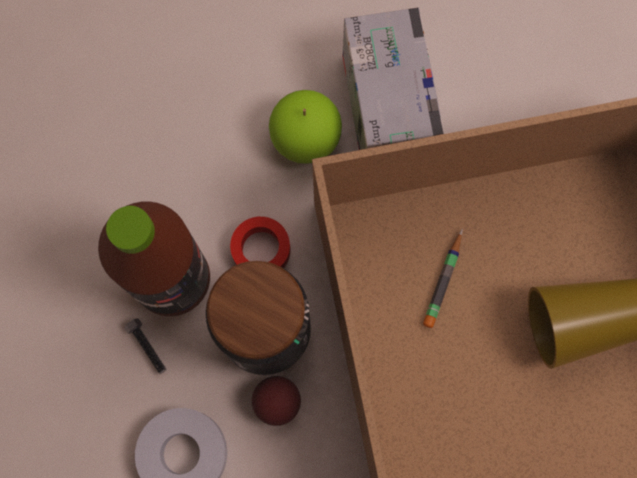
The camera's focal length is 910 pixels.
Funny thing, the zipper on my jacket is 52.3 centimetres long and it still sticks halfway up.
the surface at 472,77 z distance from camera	81.9 centimetres
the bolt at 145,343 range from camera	75.5 centimetres
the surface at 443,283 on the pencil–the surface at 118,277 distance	27.3 centimetres
